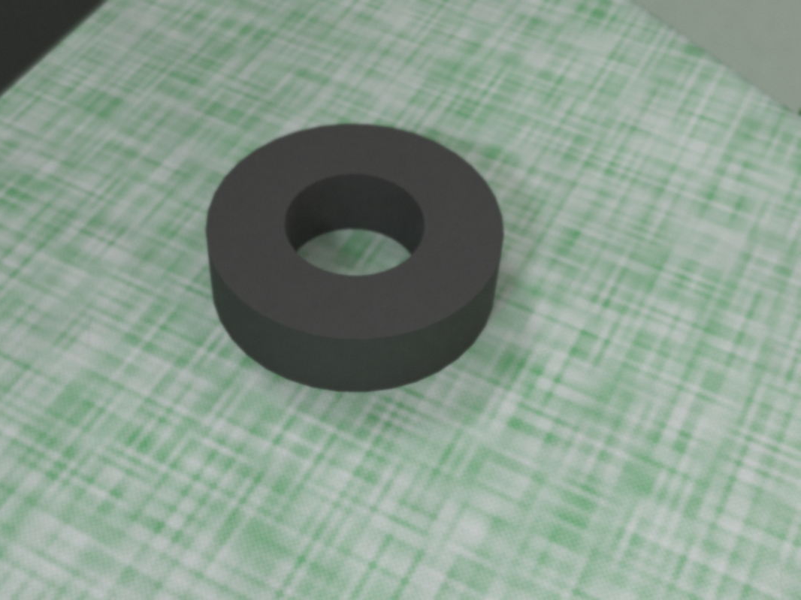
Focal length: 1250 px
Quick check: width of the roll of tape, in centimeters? 6.5 cm.
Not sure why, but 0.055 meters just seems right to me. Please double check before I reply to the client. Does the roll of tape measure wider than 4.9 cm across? Yes.
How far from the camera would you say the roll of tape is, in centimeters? 26.6 cm.
